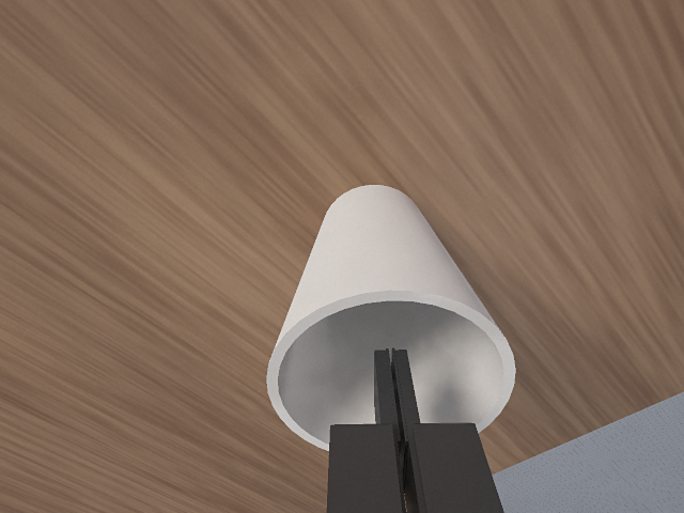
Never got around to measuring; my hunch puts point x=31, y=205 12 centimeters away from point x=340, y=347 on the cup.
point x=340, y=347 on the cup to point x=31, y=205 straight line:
15.4 centimeters.
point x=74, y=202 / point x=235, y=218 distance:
7.2 centimeters.
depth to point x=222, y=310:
21.2 centimeters.
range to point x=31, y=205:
18.2 centimeters.
